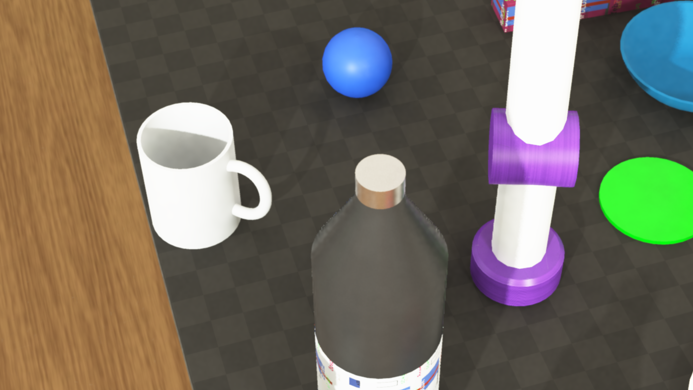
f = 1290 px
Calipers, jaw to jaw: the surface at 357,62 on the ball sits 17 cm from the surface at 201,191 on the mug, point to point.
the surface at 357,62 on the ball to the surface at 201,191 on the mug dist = 17 cm
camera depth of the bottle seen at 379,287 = 61.8 cm
